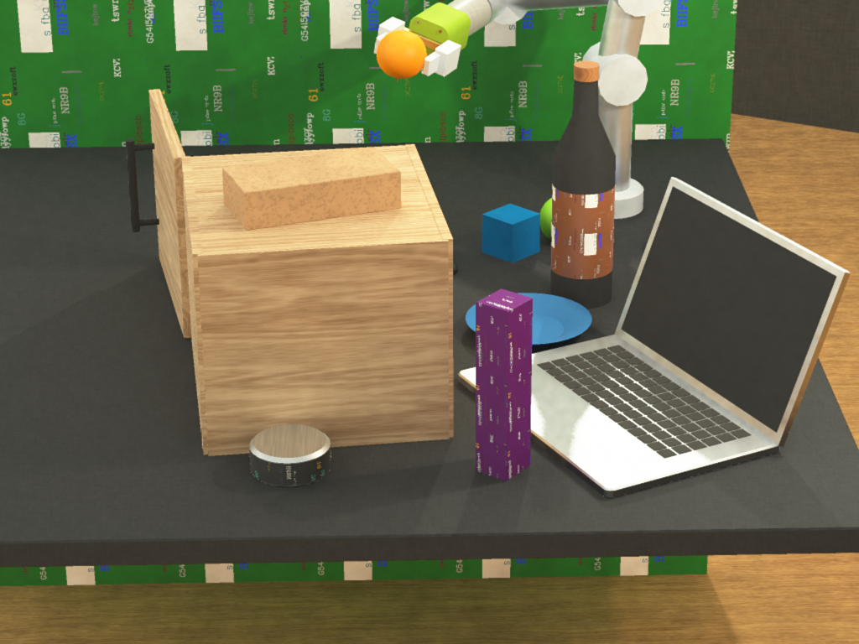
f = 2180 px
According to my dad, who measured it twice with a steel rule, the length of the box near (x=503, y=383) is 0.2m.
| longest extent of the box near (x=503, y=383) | 0.2m |
